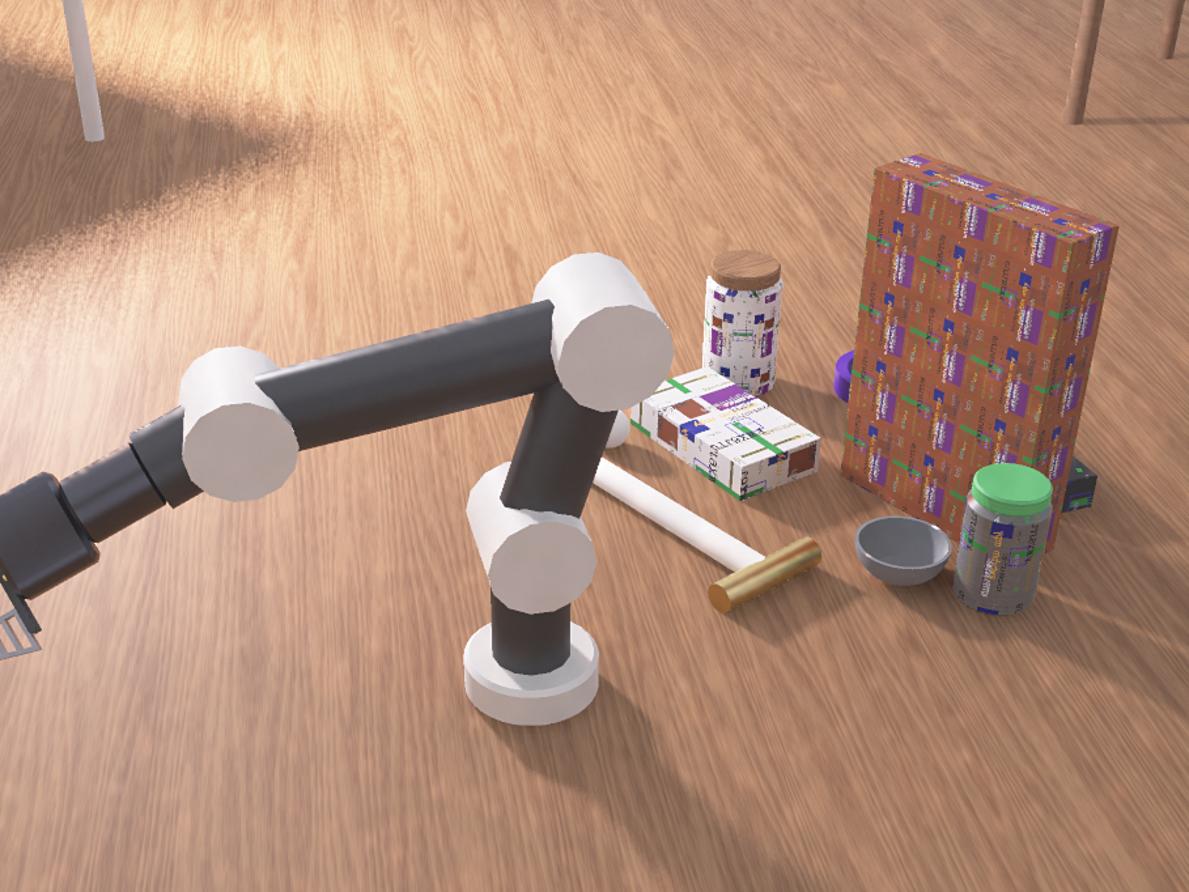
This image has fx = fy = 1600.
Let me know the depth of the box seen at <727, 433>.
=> 151 cm.
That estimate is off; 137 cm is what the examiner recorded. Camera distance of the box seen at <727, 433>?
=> 137 cm.
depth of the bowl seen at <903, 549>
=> 127 cm.
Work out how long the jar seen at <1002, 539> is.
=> 11 cm.
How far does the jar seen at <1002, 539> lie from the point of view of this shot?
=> 116 cm.
